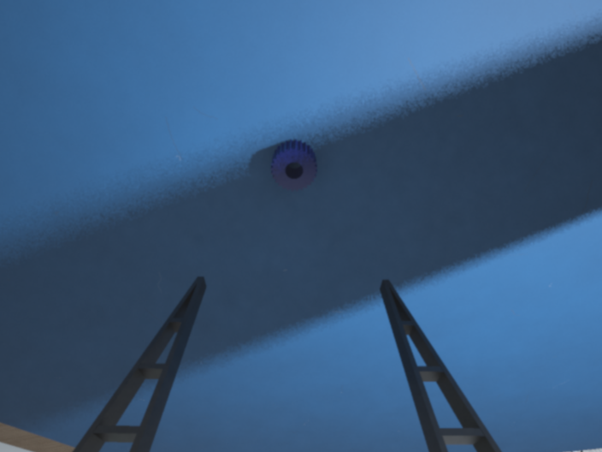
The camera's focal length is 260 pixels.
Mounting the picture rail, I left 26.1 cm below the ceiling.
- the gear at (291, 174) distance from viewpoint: 14.3 cm
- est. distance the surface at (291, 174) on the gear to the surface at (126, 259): 13.9 cm
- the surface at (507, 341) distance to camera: 26.3 cm
